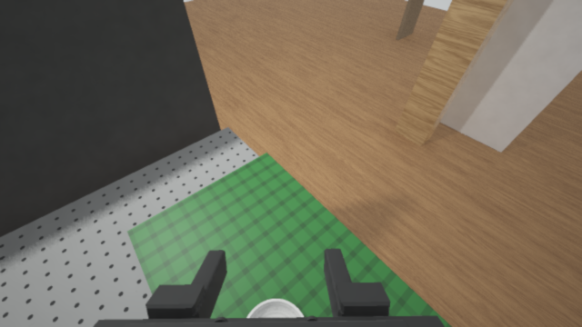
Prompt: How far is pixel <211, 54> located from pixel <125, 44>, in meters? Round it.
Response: 2.4 metres

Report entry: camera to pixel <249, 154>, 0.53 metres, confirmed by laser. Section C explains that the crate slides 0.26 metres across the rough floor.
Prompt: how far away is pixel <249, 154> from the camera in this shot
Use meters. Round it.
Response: 0.53 metres

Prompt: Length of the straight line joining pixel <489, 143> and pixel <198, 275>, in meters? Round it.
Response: 2.04 metres

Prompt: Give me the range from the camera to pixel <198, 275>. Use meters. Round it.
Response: 0.11 metres

